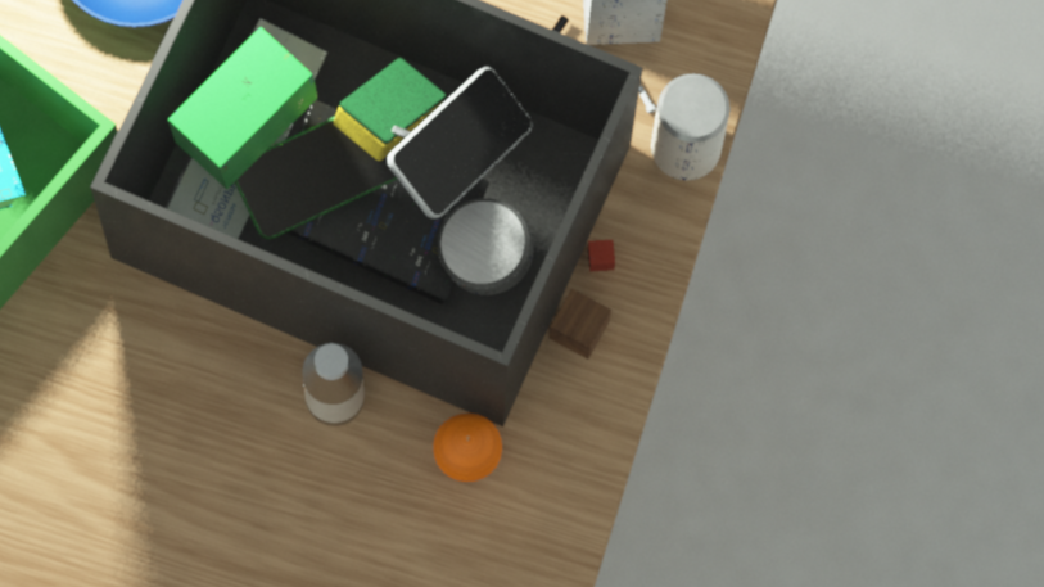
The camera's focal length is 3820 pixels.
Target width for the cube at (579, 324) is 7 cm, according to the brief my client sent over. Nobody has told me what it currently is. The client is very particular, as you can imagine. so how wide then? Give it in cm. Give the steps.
Distance ≈ 351.2 cm
Endpoints: (559, 312), (602, 335)
Size in the image = √((602 − 559)² + (335 − 312)²) = 49 px
Physical size = distance × size in the image / focal length = 351.2 × 49 / 3820 = 4.5 cm
